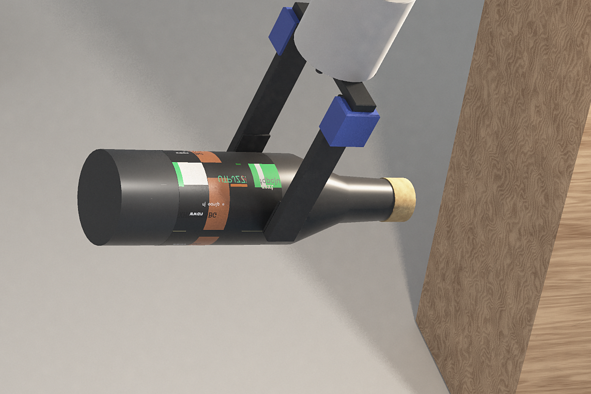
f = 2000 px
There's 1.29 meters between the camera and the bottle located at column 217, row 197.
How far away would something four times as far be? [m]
5.16 meters

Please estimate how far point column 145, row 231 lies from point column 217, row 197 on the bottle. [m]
approx. 0.05 meters

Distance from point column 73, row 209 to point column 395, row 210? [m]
approx. 1.54 meters

